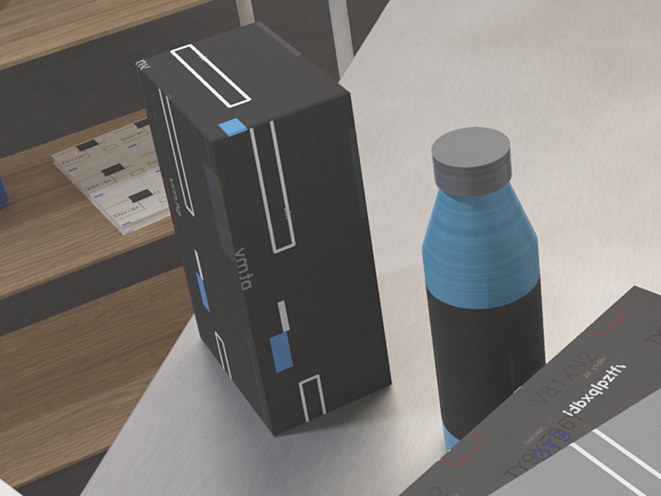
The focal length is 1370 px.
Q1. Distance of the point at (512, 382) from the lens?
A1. About 0.559m

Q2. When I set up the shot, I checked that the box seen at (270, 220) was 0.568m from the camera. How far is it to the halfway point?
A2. 0.284m

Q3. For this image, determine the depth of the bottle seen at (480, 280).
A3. About 0.529m

